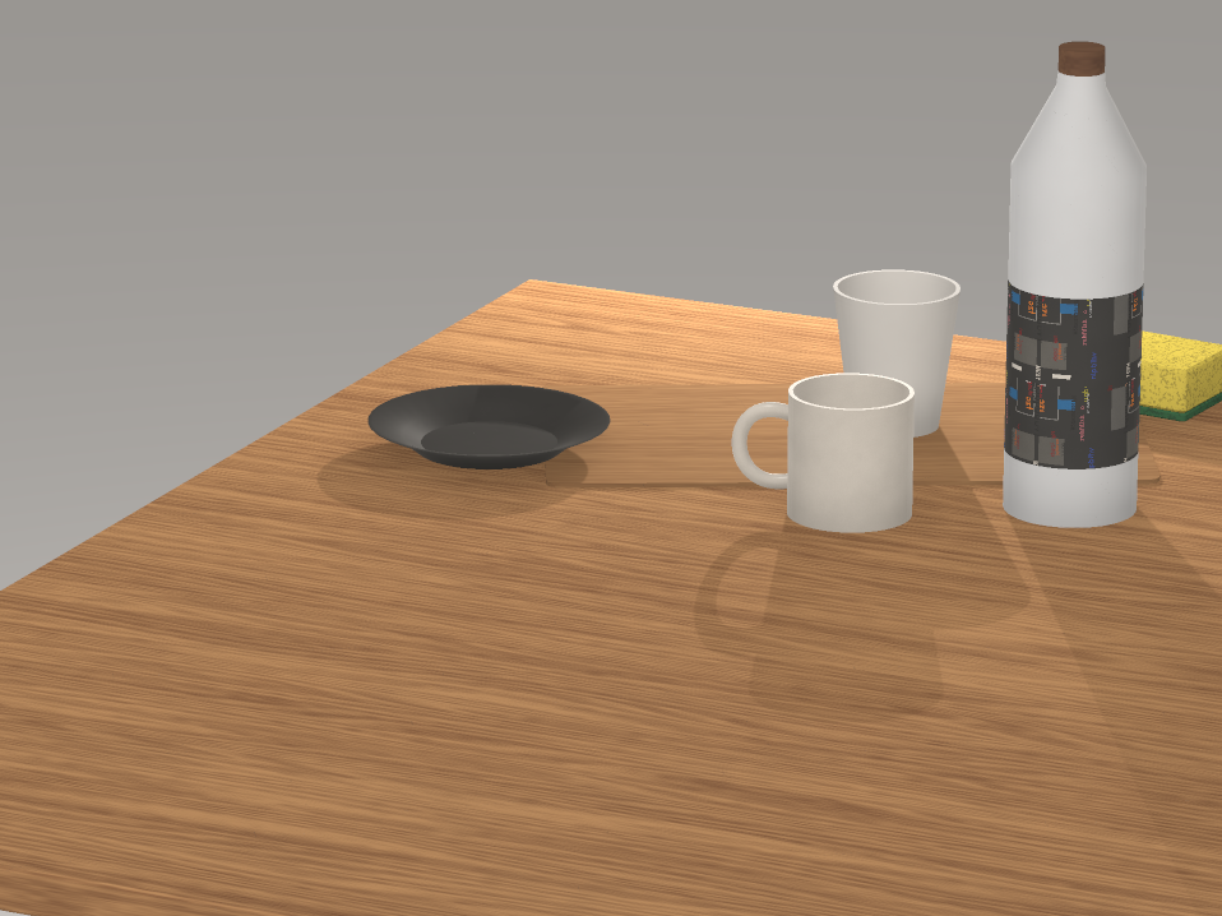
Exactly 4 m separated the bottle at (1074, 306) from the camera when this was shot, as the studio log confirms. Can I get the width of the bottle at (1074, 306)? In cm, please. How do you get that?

Depth ≈ 400.0 cm (given)
Edges: (1007, 282), (1141, 286)
Size in pixels = √((1141 - 1007)² + (286 - 282)²) = 134 px
Focal length ≈ 6220 px
True size = depth × size in pixels / focal length = 400.0 × 134 / 6220 = 8.6 cm
